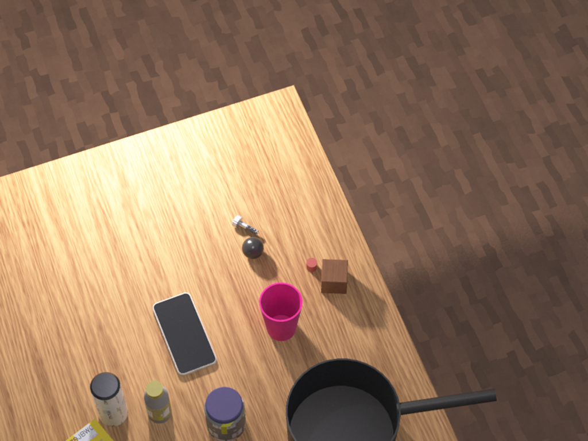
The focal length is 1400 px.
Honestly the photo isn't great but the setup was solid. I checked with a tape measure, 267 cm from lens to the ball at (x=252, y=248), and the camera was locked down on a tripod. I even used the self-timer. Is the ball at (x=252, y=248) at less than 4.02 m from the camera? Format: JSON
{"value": true}

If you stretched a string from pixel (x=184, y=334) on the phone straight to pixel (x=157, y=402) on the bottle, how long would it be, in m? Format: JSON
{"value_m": 0.19}

